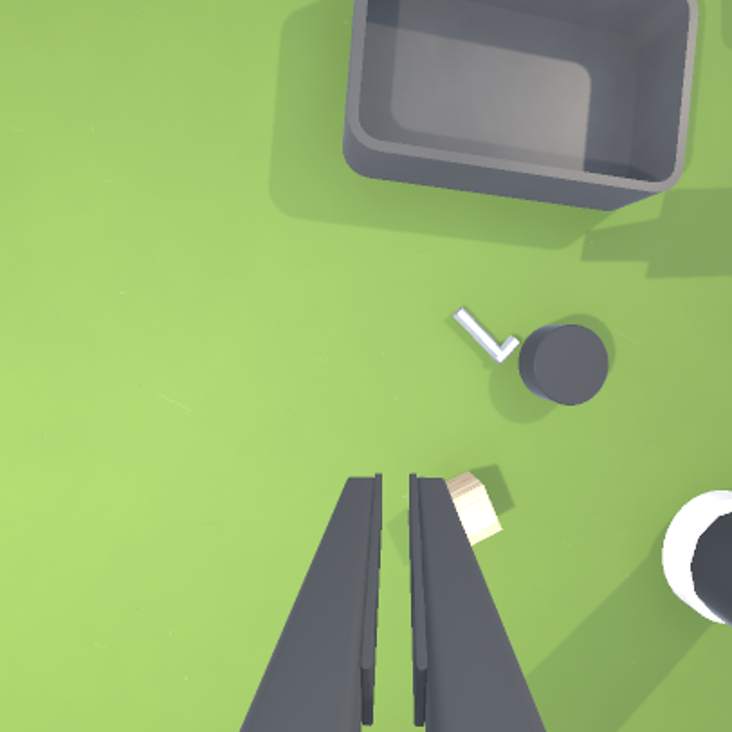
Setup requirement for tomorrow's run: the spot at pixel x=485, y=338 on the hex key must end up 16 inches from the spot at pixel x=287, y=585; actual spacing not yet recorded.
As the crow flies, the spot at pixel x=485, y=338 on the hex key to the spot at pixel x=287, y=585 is 8 inches.
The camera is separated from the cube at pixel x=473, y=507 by 11.4 inches.
